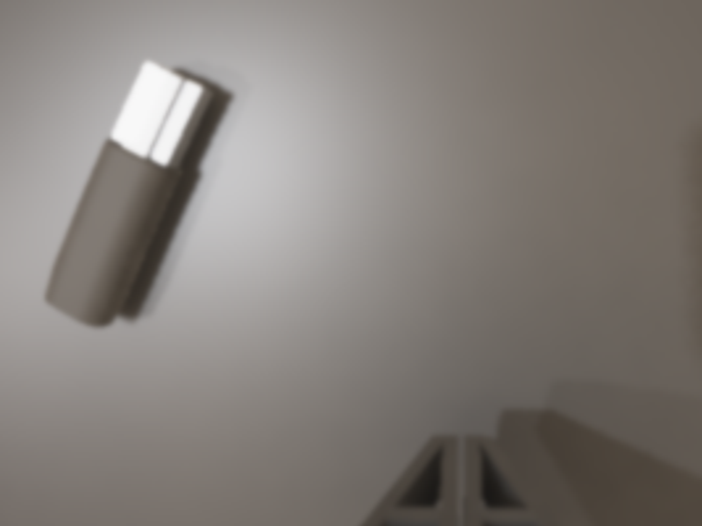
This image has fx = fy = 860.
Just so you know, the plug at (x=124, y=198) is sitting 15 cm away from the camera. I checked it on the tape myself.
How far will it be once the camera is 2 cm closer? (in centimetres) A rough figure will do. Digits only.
13

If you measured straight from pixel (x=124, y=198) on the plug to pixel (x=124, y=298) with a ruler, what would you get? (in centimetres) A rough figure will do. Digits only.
2

